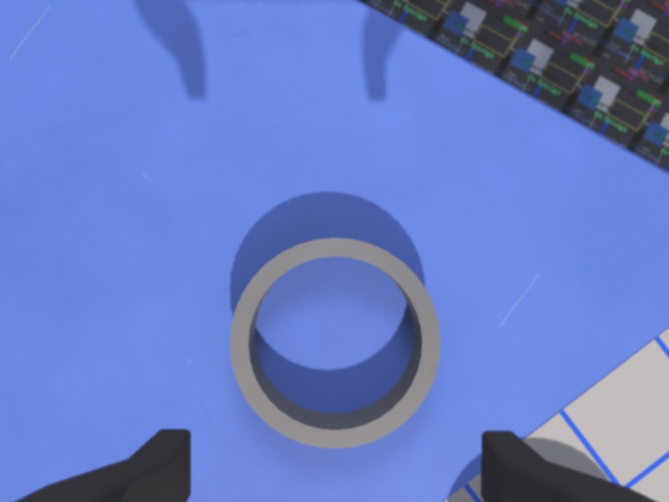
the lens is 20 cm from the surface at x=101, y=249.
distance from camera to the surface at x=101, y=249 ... 20 cm
